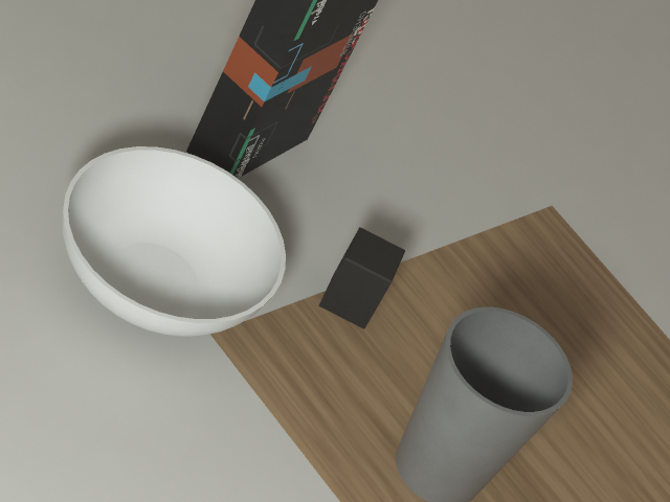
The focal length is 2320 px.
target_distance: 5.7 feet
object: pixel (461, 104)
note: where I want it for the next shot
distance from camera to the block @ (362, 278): 4.8 feet
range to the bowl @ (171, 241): 4.8 feet
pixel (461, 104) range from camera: 5.5 feet
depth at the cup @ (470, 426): 4.4 feet
